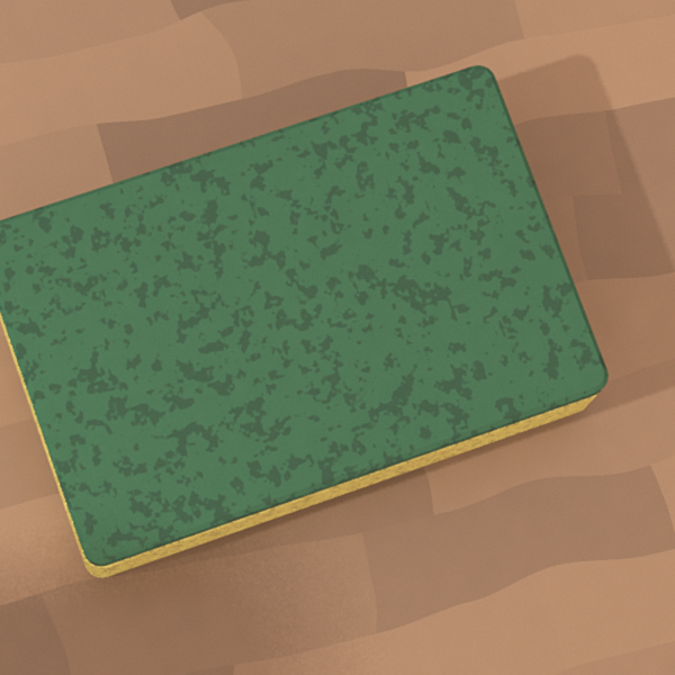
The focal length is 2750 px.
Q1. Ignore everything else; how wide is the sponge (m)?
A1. 0.073 metres.

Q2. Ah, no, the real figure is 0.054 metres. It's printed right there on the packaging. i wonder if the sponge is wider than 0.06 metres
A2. No.

